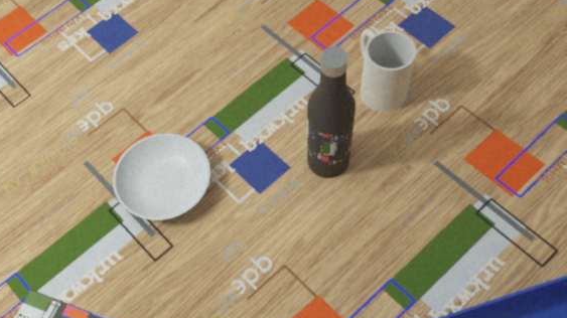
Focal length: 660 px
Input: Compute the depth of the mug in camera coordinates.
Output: The depth is 35.8 inches.
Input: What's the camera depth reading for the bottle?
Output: Close to 31.5 inches.
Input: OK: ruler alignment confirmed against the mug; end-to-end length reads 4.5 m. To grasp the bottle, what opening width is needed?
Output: It's about 2.3 inches across.
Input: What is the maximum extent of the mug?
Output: It looks closer to 4.5 inches, so I'd double-check that 4.5 m.
